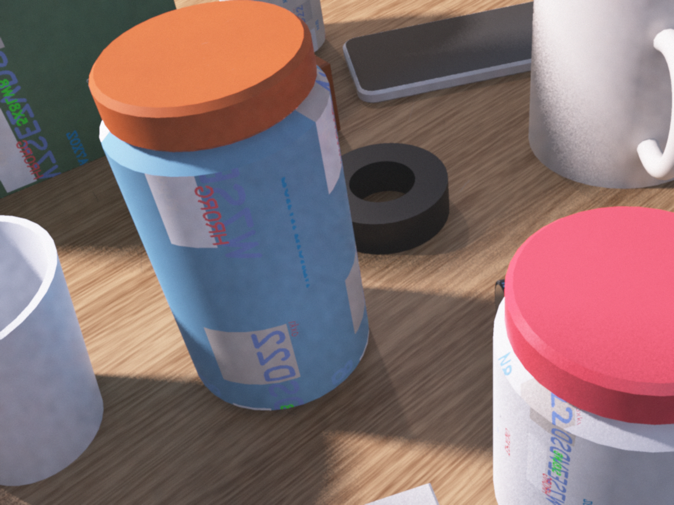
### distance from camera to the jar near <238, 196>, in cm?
22.4 cm, roughly.

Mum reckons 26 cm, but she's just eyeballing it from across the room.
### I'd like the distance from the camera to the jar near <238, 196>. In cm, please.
It's about 22.4 cm away.

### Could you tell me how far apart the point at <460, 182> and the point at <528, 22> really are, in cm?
15.7 cm or so.

